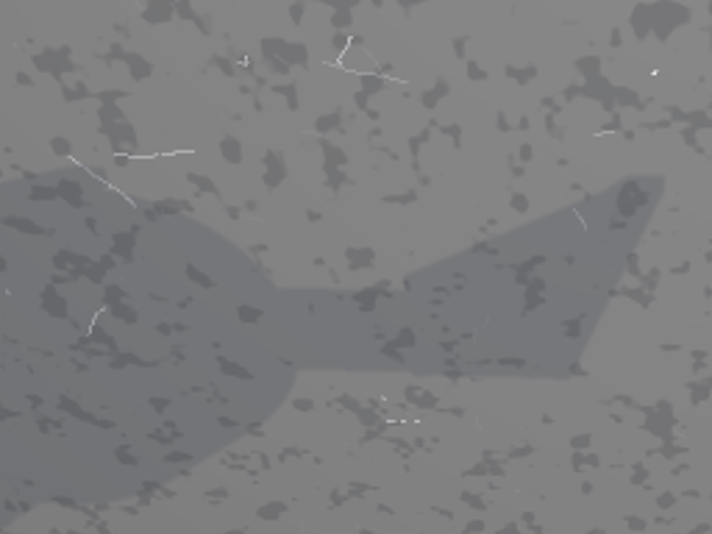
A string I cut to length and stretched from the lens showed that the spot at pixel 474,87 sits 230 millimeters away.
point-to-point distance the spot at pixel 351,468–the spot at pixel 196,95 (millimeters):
121
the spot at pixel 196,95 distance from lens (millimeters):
244
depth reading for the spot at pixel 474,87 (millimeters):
230
